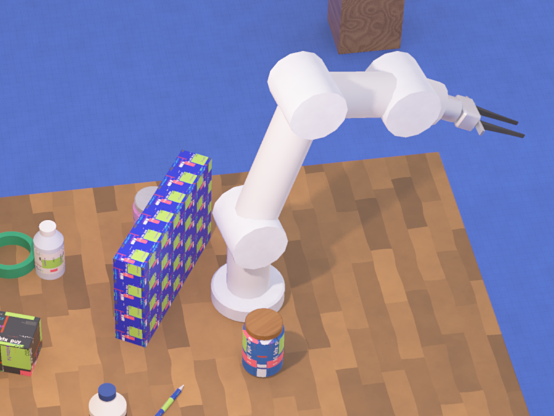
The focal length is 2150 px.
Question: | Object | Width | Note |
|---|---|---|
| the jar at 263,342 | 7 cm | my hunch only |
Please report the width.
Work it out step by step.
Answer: Distance from the camera ≈ 368.5 cm
Opposite edges: (242, 341), (283, 343)
Size in the image = √((283 - 242)² + (343 - 341)²) = 41 px
True size = distance from the camera · size in the image / focal length = 368.5 · 41 / 2150 = 7.0 cm
